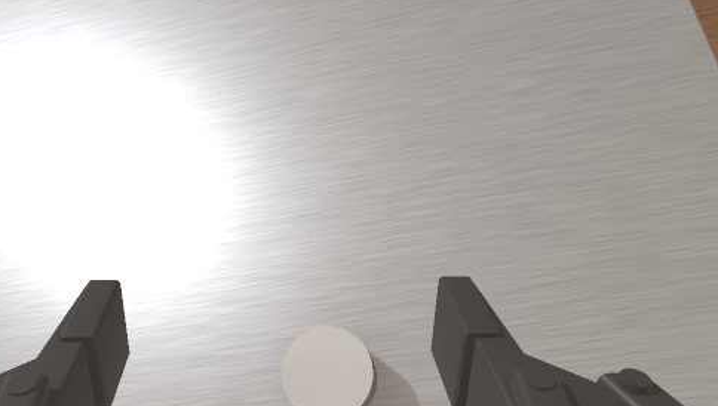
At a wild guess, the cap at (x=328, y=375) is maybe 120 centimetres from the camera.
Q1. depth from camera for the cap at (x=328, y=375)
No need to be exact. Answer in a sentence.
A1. The depth is 24 centimetres.

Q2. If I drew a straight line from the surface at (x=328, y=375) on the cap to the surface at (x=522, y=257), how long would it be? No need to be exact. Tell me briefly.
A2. Straight line: 10 centimetres.

